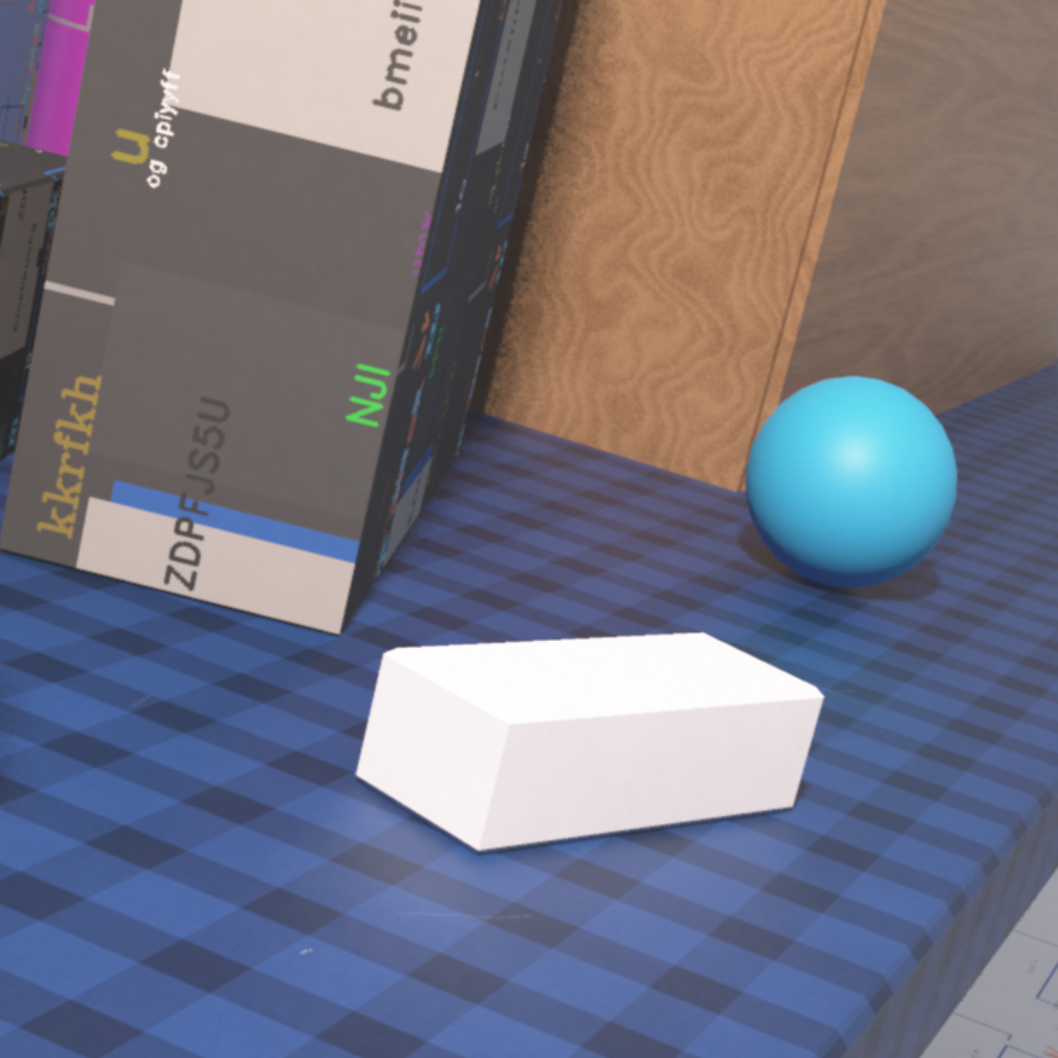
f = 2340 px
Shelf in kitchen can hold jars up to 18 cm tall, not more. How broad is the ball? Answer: 4 cm.
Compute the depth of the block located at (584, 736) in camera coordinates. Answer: 32 cm.
